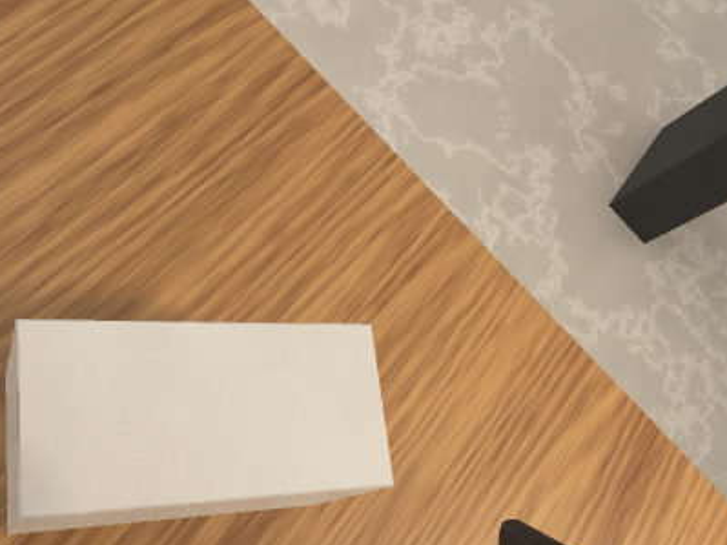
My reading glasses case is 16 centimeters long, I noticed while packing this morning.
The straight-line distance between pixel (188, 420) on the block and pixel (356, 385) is 4.5 centimeters.
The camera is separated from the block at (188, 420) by 16.9 centimeters.
